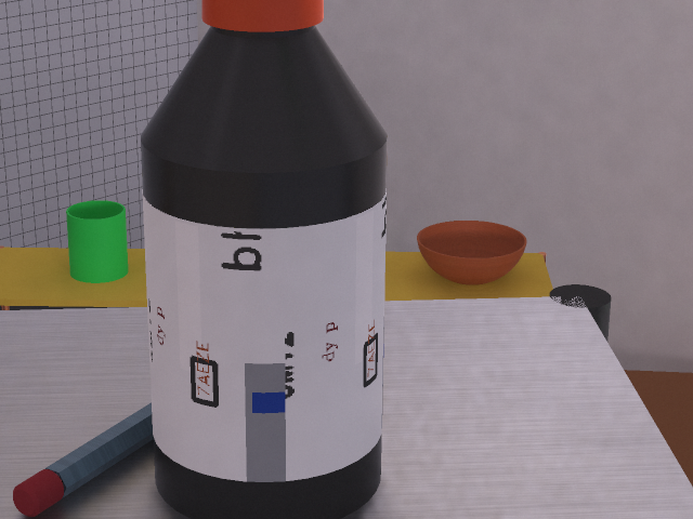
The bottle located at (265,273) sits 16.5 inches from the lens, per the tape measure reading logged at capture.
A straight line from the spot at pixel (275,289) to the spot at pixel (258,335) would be 0.6 inches long.
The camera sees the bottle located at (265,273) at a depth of 16.5 inches.
